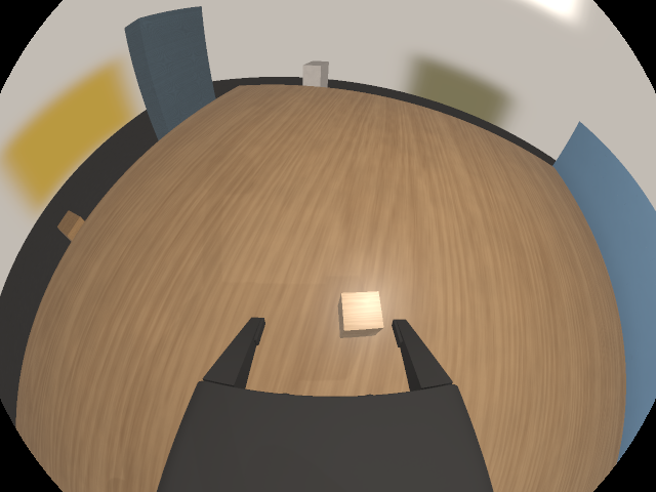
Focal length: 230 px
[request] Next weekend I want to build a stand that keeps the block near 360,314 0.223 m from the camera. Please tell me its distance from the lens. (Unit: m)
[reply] 0.164 m
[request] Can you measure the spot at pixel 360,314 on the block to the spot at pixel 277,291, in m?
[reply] 0.082 m
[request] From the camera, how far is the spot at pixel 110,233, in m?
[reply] 0.228 m
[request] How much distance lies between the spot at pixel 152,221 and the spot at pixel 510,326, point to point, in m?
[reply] 0.469 m
